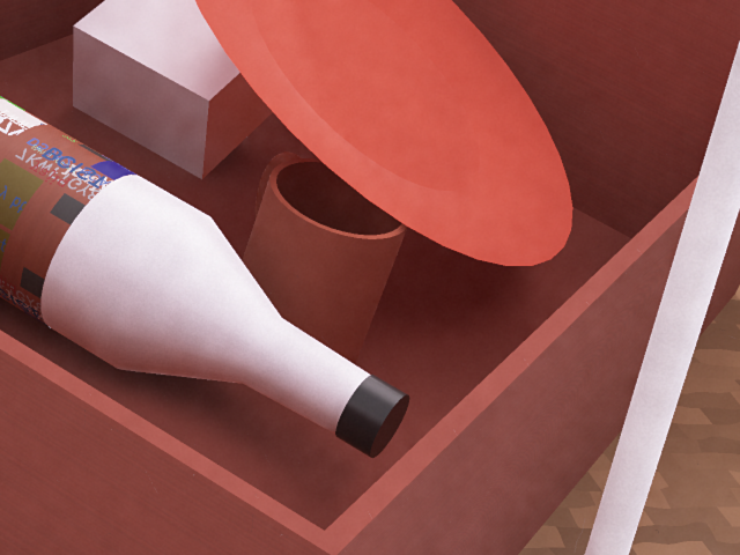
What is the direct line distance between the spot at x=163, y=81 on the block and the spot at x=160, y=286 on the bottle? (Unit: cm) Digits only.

20.4

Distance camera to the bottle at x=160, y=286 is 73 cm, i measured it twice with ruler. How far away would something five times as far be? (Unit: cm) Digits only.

365

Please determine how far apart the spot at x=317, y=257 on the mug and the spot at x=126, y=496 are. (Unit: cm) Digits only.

31.9

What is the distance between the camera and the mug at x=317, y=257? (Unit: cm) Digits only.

78.2

